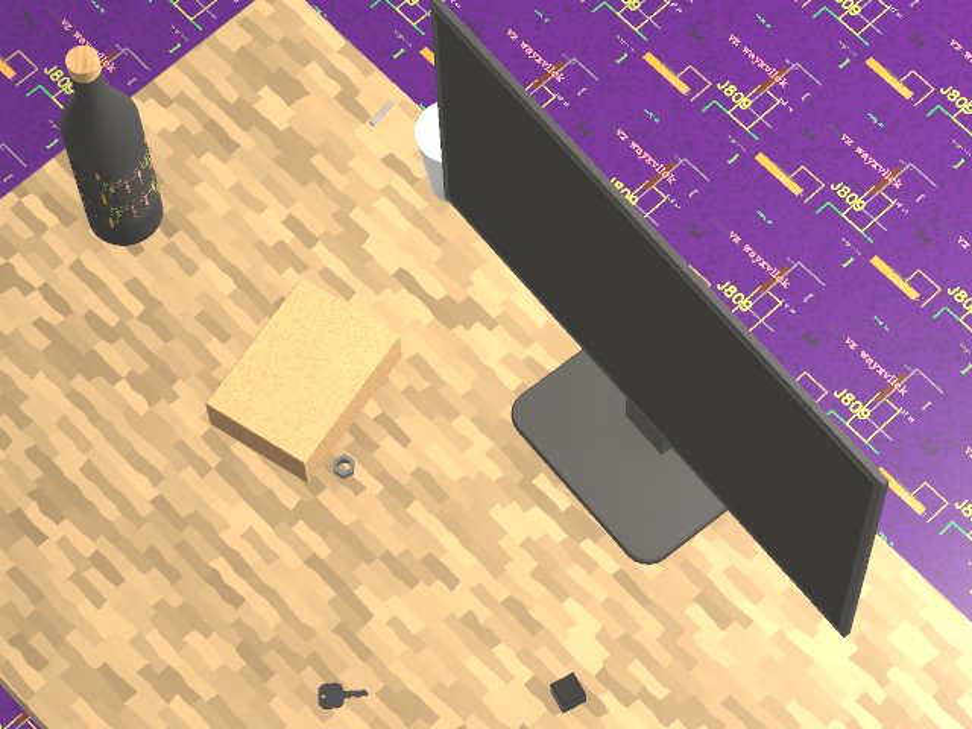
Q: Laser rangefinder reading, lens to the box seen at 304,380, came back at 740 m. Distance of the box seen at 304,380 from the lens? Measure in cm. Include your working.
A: 740 m can't be right, so I'll go by the picture.
True span ≈ 12.2 cm
Endpoints: (254, 342), (356, 417)
Apparent span = √((356 - 254)² + (417 - 342)²) = 127 px
Focal length ≈ 2990 px
Depth = focal length · true span / apparent span = 2990 · 12.2 / 127 = 287.2 cm
